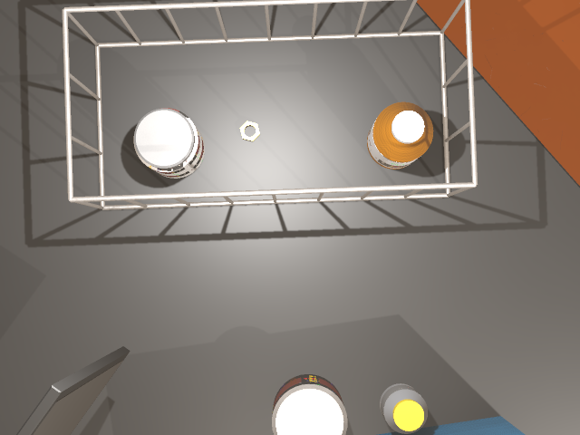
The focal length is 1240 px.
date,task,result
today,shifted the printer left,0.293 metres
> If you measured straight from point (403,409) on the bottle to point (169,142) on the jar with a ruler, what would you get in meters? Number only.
0.347
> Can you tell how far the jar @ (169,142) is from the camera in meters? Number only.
1.197
